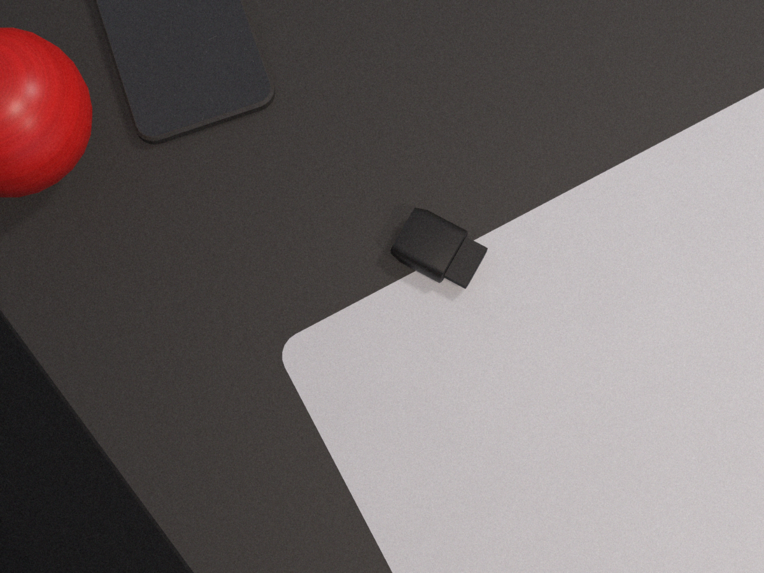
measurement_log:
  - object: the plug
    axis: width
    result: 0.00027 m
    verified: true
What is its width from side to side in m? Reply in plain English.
0.00027 m can't be right. It looks like about 0.03 m.
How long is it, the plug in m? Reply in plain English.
Around 0.043 m long.
